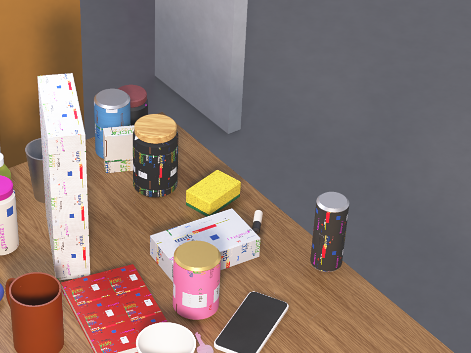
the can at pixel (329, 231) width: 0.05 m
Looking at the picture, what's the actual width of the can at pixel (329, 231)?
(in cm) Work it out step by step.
Physical size = 5.0 cm (given)
Answer: 5.0 cm
